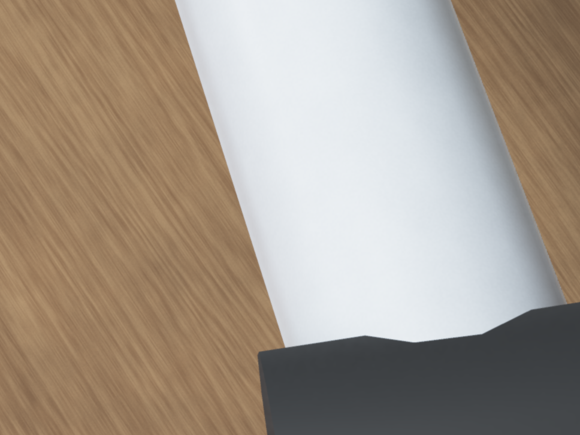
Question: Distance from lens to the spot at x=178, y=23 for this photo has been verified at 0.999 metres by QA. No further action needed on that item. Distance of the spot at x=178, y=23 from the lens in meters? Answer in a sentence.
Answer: Along the camera's viewing axis, the spot at x=178, y=23 is 0.999 metres out.

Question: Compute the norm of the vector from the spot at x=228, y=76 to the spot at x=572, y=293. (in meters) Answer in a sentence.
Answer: Taking depth into account, the spot at x=228, y=76 and the spot at x=572, y=293 are 0.426 metres apart.

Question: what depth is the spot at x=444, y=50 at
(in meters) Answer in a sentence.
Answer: Relative to the camera, the spot at x=444, y=50 sits at a depth of 0.551 metres.

